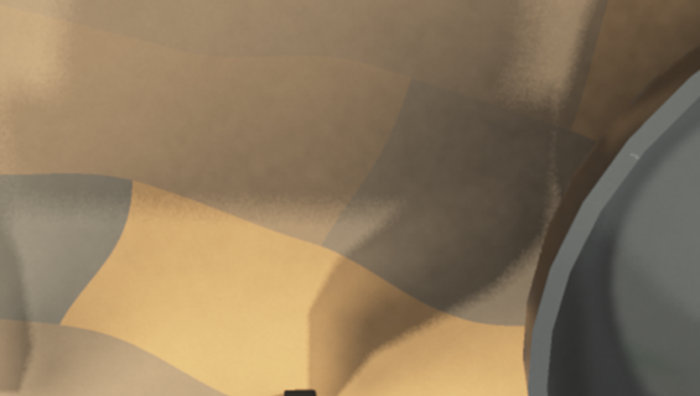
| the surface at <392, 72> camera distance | 14 centimeters |
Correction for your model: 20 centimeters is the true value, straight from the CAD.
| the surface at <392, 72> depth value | 20 centimeters |
